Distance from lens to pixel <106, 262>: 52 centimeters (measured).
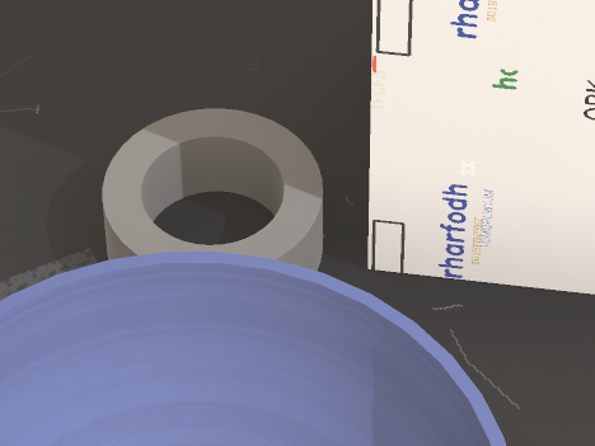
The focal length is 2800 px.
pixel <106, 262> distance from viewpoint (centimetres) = 52
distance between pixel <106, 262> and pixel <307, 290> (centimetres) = 3.8
